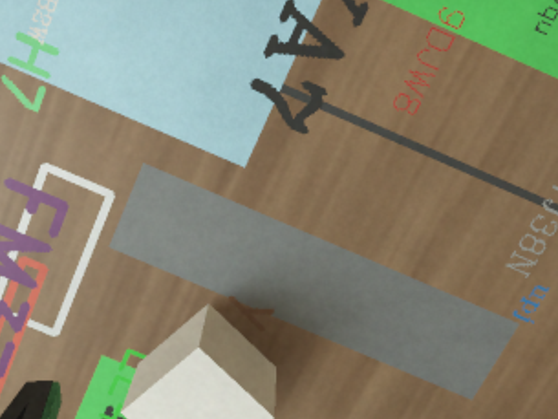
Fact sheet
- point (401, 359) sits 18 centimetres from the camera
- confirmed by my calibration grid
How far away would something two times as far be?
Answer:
36 centimetres.
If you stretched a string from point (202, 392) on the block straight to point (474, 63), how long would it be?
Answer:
9 centimetres.
